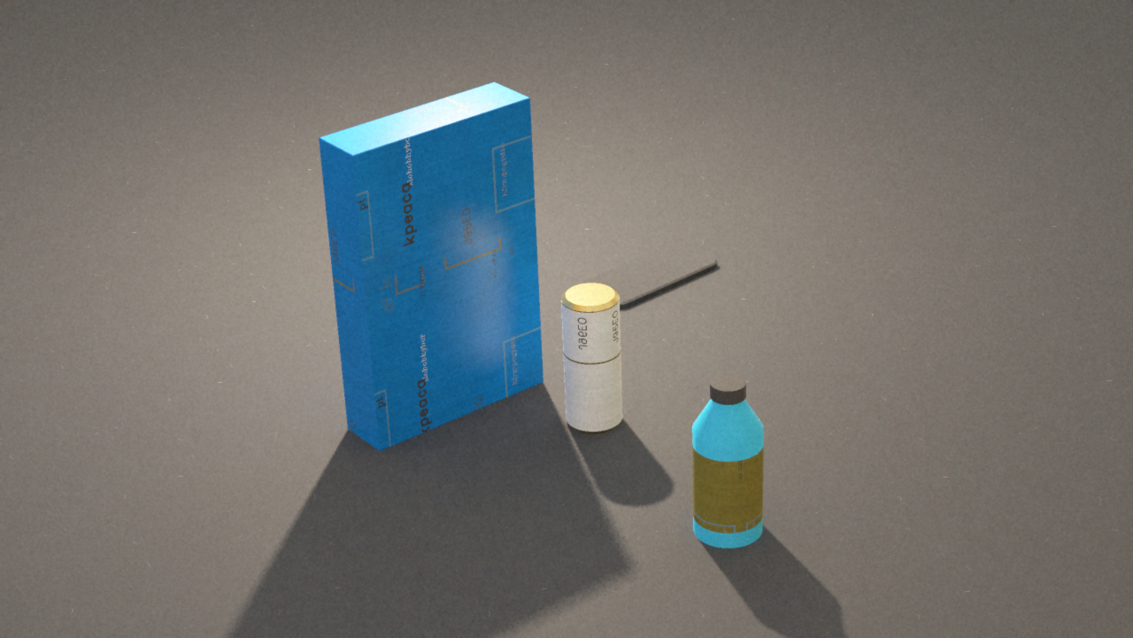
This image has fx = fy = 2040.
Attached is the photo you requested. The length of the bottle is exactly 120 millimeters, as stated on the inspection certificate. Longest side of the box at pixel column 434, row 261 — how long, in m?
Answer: It's 0.24 m long.
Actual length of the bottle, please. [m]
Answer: 0.12 m end to end.
